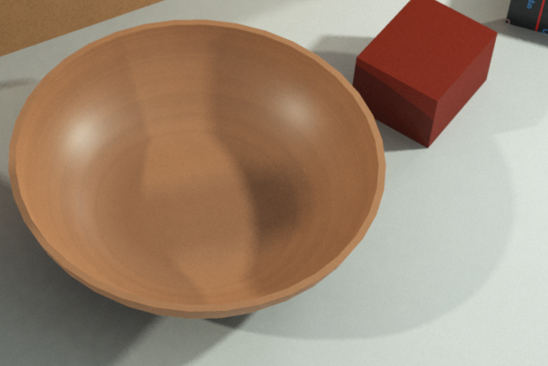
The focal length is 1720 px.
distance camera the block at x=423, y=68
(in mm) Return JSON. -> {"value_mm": 748}
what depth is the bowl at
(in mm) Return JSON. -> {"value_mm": 739}
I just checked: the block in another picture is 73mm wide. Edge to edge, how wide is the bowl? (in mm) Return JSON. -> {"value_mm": 152}
